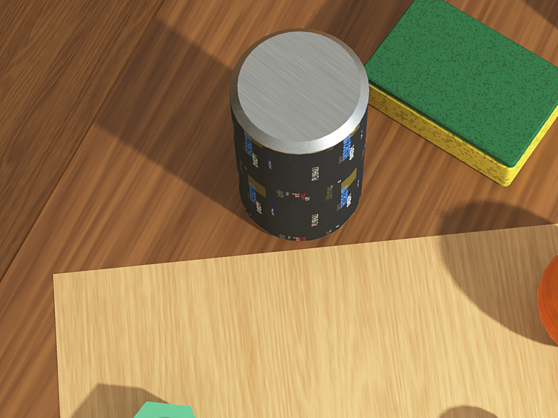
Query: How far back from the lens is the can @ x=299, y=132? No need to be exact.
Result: 29 inches
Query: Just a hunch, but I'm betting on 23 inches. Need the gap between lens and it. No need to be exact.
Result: 29 inches
